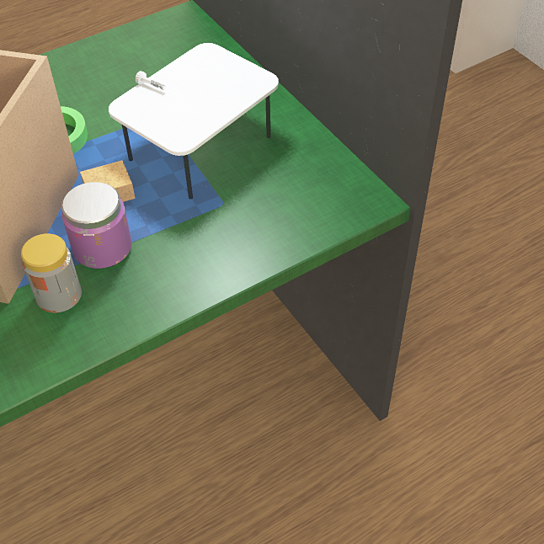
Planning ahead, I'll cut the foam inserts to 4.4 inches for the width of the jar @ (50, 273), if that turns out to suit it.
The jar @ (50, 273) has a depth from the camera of 41.8 inches.
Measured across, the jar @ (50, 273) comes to 2.3 inches.
